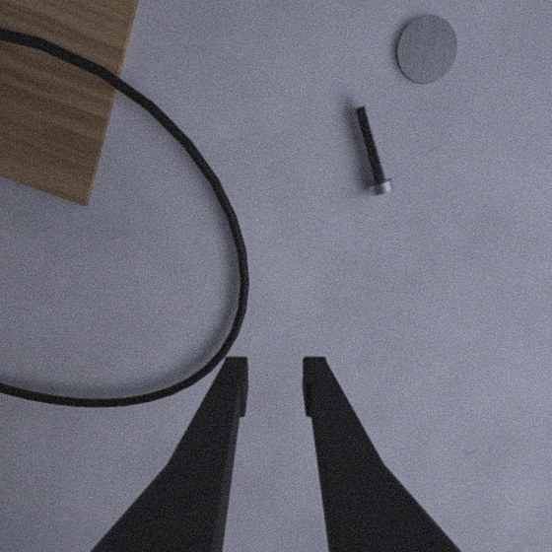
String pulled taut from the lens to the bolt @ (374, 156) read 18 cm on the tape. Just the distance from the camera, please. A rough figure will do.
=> 18 cm
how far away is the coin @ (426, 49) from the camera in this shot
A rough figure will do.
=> Roughly 17 cm
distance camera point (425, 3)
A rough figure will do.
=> Roughly 17 cm
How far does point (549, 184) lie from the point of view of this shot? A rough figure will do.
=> Roughly 19 cm
